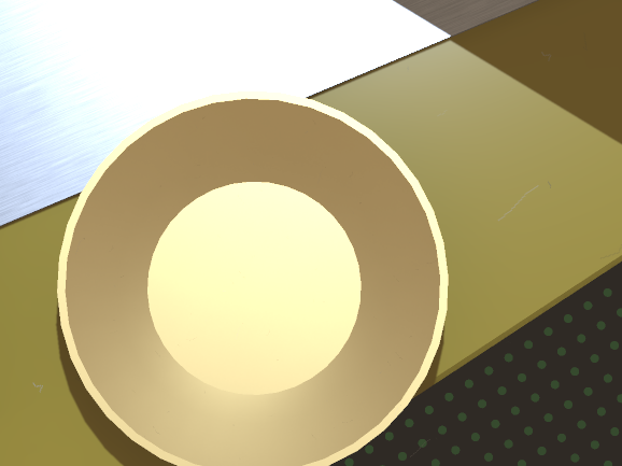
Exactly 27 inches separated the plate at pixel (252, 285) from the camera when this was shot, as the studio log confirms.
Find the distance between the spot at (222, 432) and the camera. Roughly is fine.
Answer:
~27 inches.
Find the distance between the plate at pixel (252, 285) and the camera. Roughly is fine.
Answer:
27 inches.
